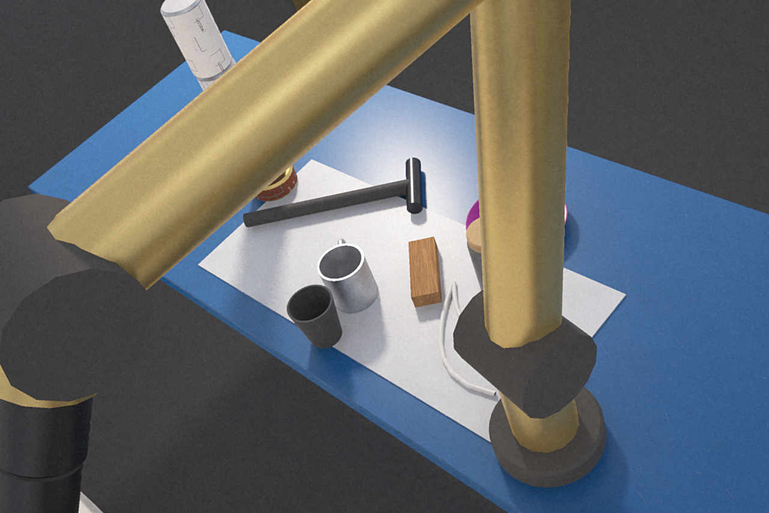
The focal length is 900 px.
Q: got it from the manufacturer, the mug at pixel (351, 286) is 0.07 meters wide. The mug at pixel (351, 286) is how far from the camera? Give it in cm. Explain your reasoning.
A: Physical size ≈ 7.0 cm (your figure)
Endpoints: (326, 286), (368, 266)
Size in the image = √((368 - 326)² + (286 - 266)²) = 47 px
Depth = focal length × physical size / size in the image = 900 × 7.0 / 47 = 134.0 cm
